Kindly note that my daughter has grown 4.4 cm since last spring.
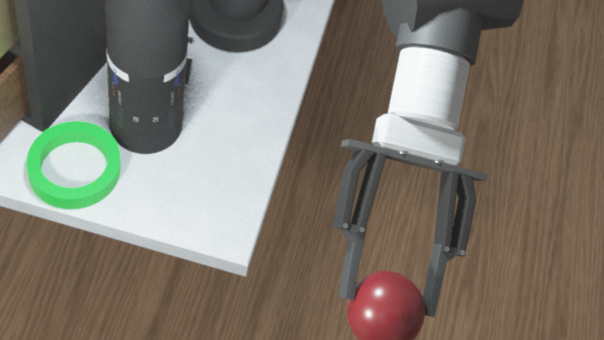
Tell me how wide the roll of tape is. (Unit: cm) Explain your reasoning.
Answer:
Depth ≈ 114.0 cm
Edges: (26, 165), (119, 165)
Span in pixels = 119 - 26 = 93 px
Focal length ≈ 990 px
True span = depth · span in pixels / focal length = 114.0 · 93 / 990 = 10.7 cm
